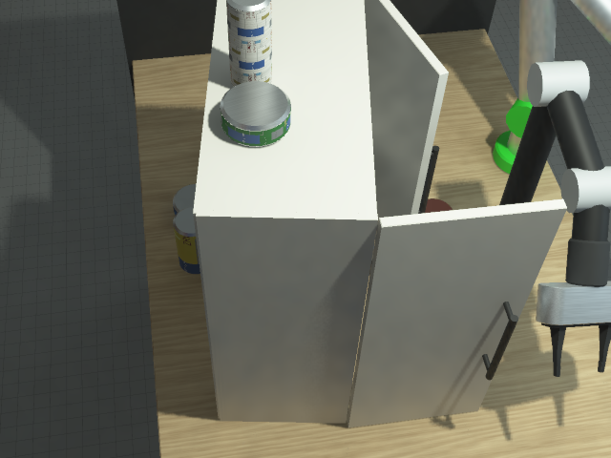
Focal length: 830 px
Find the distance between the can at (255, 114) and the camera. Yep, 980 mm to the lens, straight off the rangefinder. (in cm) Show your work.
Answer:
Depth = 98.0 cm (your figure)
There's nothing to calculate: the depth is 98.0 cm.
